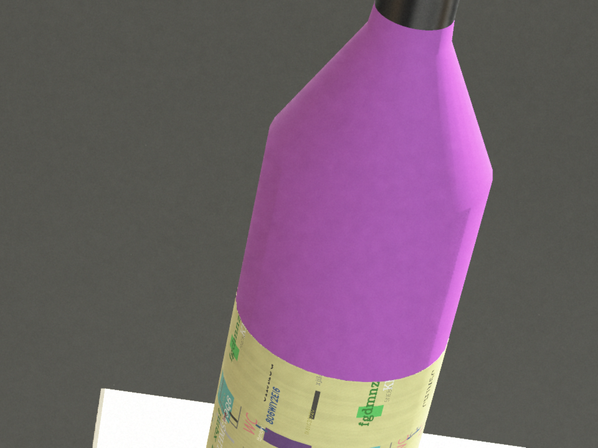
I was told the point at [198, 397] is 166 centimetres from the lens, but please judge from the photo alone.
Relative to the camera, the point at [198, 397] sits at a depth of 224 centimetres.
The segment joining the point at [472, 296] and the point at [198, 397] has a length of 44 centimetres.
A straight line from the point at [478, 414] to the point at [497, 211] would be 46 centimetres long.
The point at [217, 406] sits 81 centimetres from the camera.
